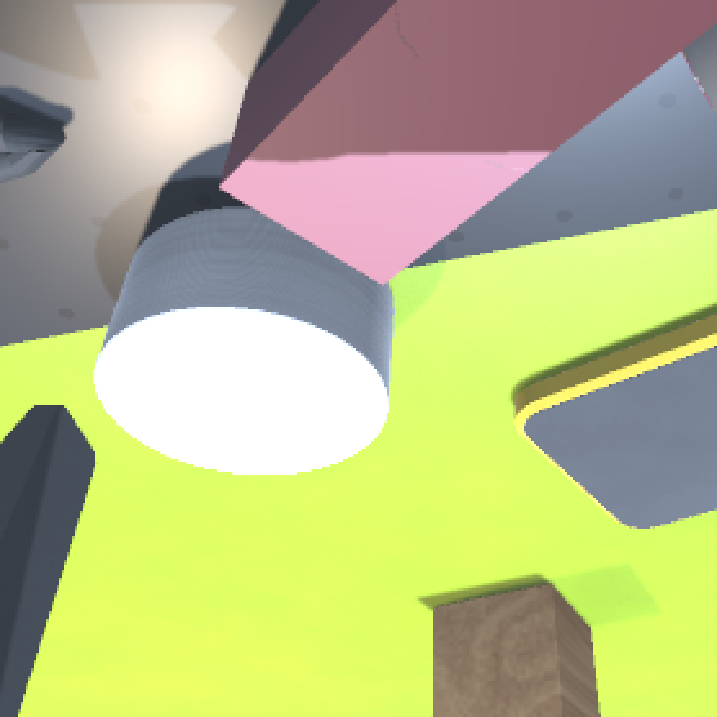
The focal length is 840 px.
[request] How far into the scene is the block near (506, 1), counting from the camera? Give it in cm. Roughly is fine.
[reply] 10
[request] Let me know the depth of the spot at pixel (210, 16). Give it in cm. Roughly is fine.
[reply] 13
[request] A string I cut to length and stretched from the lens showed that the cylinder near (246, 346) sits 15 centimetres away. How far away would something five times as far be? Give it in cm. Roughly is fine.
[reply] 75
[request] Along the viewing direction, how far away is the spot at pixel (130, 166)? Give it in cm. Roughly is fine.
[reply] 15
